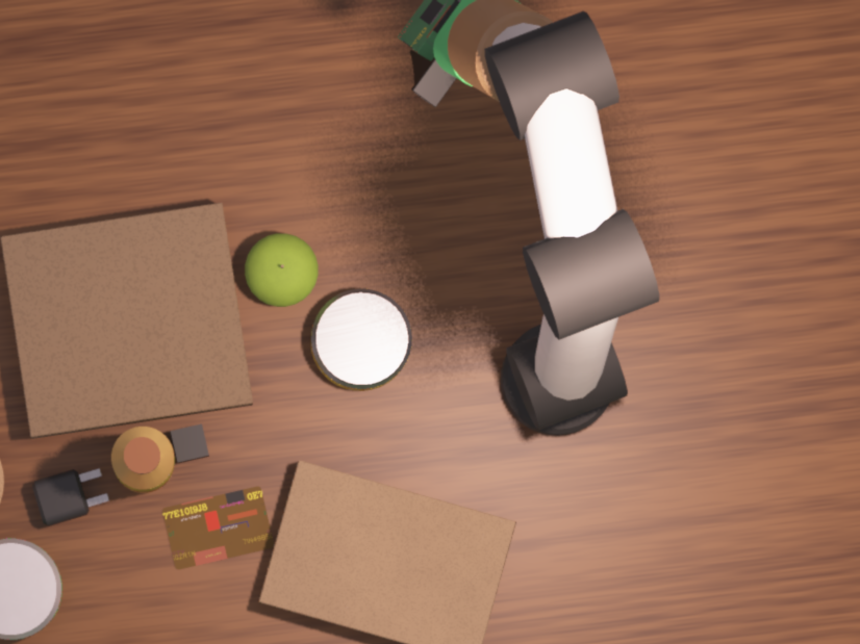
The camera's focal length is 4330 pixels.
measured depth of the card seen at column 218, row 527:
3.67 meters
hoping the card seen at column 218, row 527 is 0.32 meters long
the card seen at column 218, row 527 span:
0.09 meters
